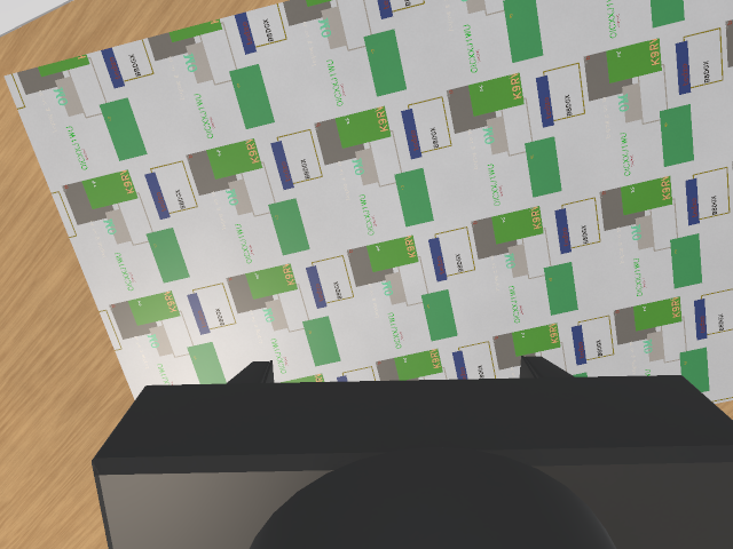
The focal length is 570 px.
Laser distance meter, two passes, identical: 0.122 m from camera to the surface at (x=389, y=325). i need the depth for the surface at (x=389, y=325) 0.122 m.
